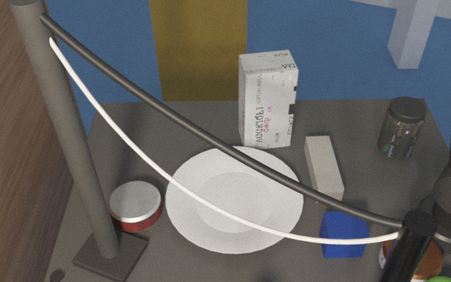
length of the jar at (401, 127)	11.3 cm.
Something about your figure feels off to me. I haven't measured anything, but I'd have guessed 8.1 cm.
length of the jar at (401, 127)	11.3 cm.
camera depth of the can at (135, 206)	74 cm.
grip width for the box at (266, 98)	9.8 cm.
